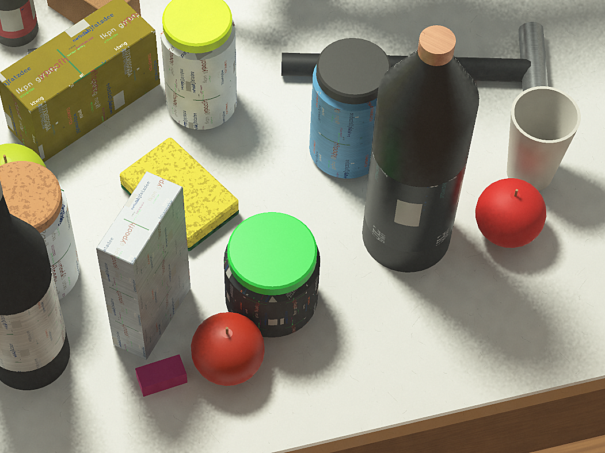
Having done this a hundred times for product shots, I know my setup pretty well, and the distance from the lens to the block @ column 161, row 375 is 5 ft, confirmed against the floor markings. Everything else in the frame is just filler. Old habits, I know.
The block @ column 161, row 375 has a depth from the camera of 5 ft.
